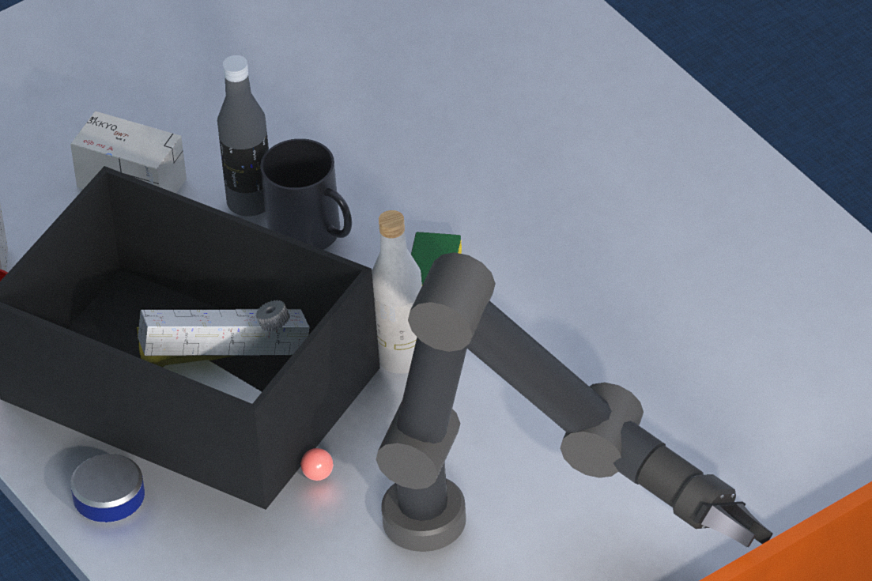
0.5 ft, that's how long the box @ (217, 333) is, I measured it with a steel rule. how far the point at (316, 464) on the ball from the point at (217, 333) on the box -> Straight-line distance, the point at (316, 464) on the ball to the point at (217, 333) on the box: 0.5 ft.
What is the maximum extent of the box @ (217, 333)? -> Along its longest axis, the box @ (217, 333) measures 0.5 ft.
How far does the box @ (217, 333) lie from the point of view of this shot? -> The box @ (217, 333) has a depth from the camera of 12.5 ft.
